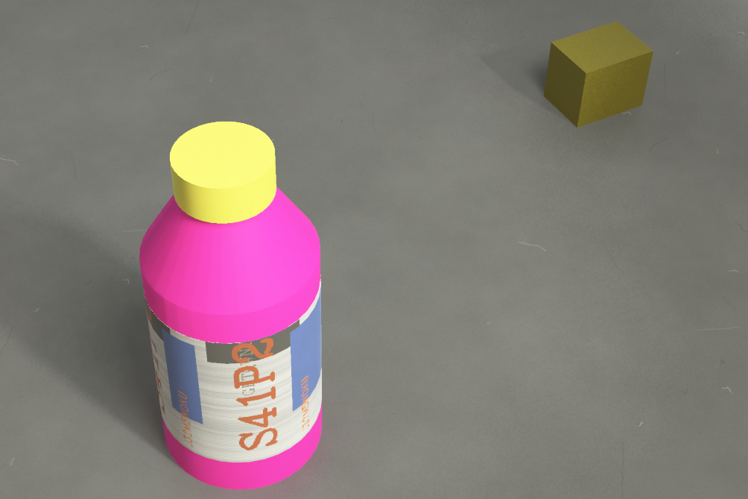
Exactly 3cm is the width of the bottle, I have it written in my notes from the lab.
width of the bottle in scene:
3cm
